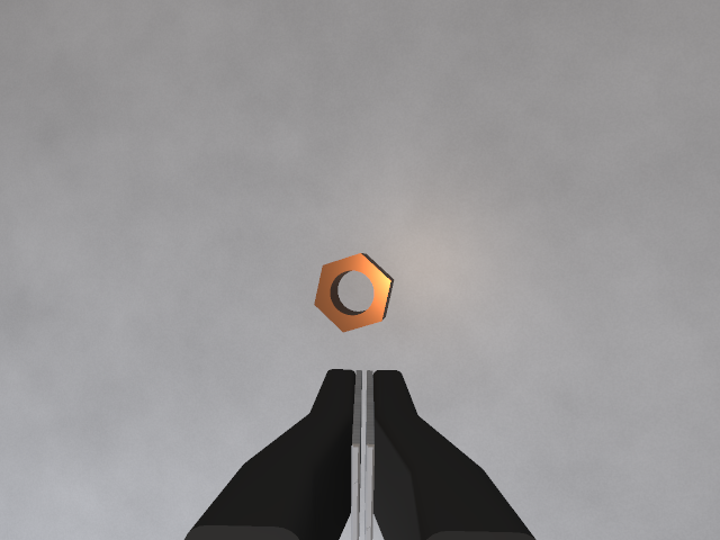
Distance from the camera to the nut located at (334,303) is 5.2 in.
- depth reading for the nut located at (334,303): 5.2 in
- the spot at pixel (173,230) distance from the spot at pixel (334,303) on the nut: 2.4 in
